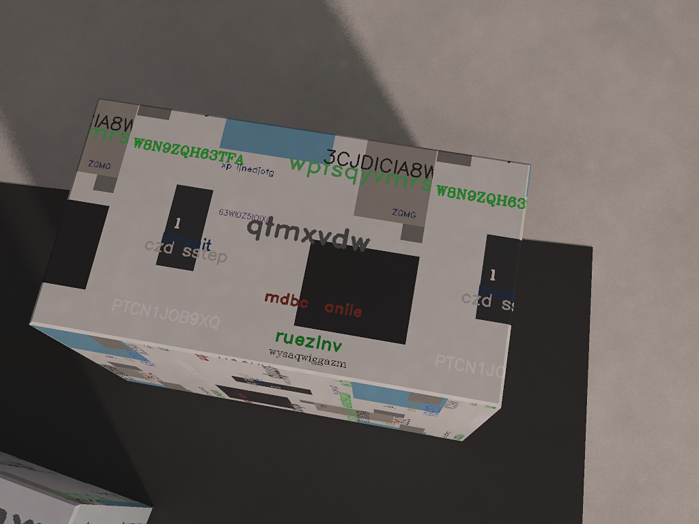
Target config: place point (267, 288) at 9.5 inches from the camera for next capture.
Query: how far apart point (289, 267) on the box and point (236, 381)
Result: ~1.9 inches.
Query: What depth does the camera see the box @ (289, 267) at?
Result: ~8.2 inches.
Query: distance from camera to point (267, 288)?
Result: ~8.2 inches.
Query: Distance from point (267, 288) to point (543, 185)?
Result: ~5.7 inches.
